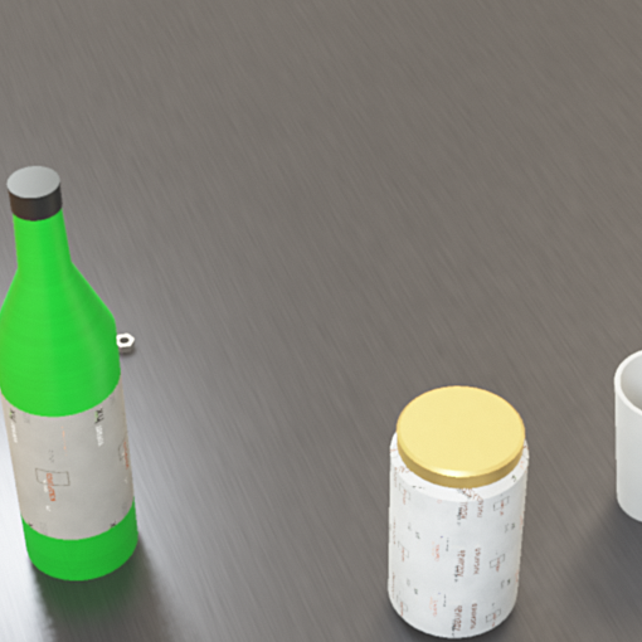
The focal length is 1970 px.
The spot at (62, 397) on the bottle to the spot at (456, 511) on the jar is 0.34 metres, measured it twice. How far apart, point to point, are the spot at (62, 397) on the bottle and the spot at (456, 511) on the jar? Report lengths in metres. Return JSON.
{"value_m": 0.34}

